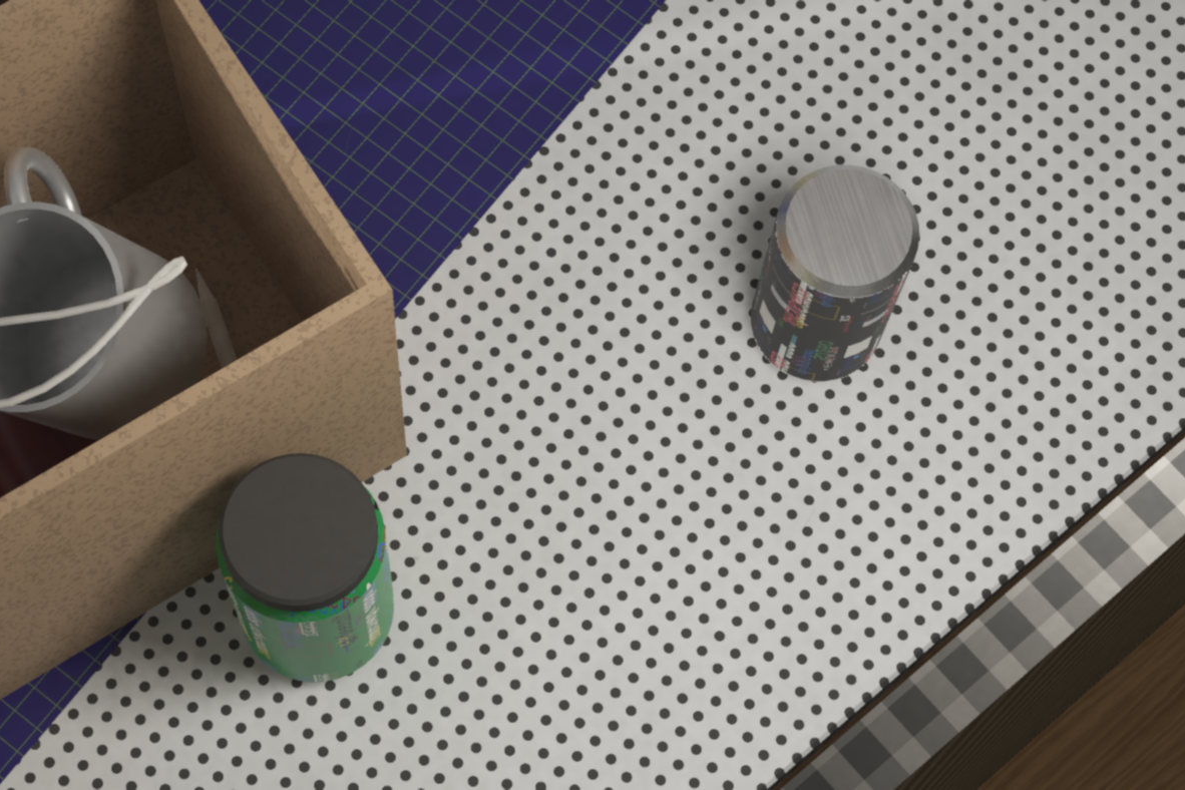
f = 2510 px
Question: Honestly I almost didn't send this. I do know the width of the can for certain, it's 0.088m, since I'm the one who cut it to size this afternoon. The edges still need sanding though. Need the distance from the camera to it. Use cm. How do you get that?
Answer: True span = 8.8 cm (your figure)
Edges: (767, 251), (898, 295)
Span in pixels = sqrt((898 - 767)**2 + (295 - 251)**2) = 138 px
Distance from the camera = focal length * true span / span in pixels = 2510 * 8.8 / 138 = 160.1 cm
